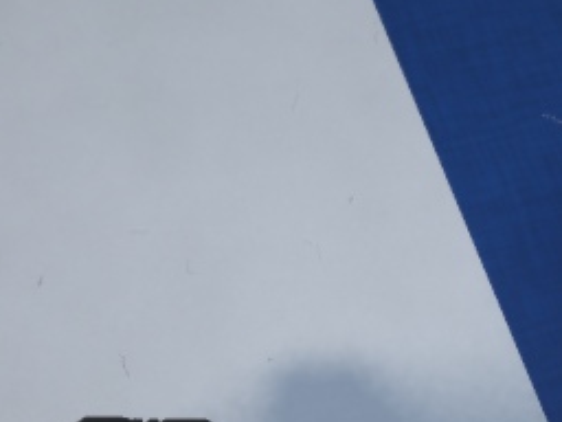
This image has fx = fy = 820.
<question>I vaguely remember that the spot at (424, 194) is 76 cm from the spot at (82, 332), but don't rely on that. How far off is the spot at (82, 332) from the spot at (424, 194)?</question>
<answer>9 cm</answer>
